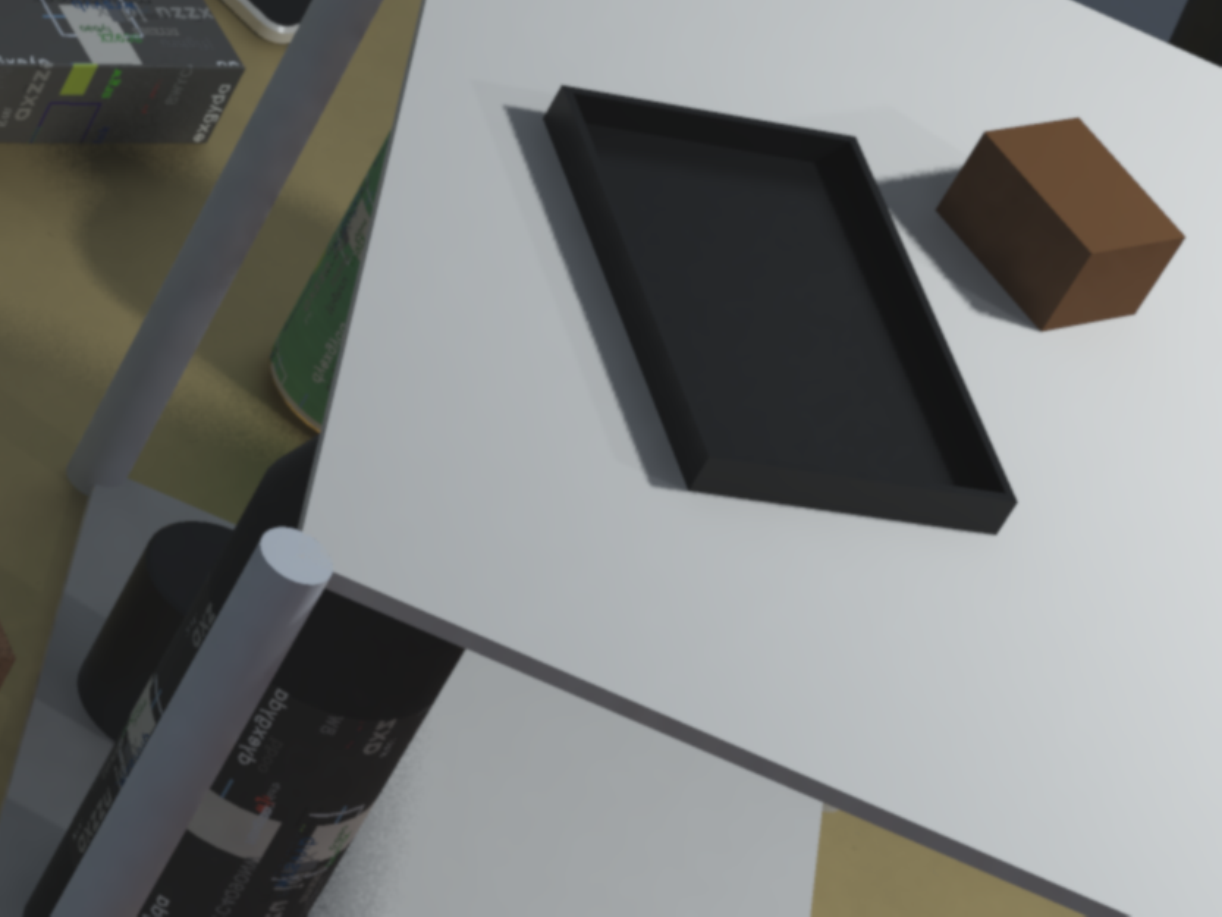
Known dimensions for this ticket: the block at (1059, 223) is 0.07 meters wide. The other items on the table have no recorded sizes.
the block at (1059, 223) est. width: 0.07 meters
